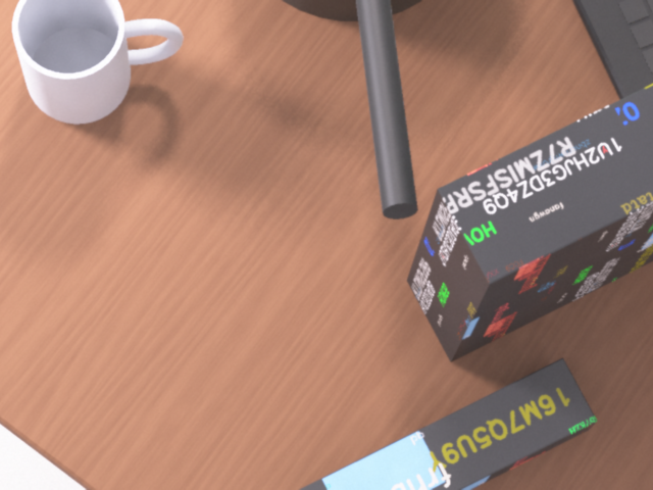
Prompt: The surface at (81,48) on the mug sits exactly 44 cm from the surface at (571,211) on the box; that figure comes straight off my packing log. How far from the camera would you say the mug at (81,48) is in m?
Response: 1.564 m

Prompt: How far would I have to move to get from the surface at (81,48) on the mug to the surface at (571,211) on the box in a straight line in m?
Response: 0.44 m

